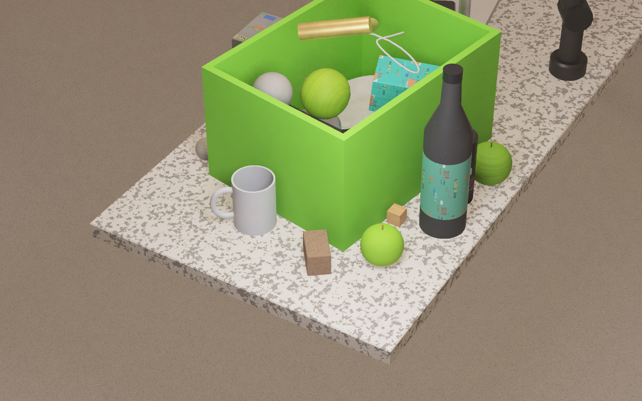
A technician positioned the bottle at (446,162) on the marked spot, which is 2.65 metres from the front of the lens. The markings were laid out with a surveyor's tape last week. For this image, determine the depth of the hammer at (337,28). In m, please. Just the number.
2.62
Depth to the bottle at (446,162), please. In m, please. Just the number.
2.65
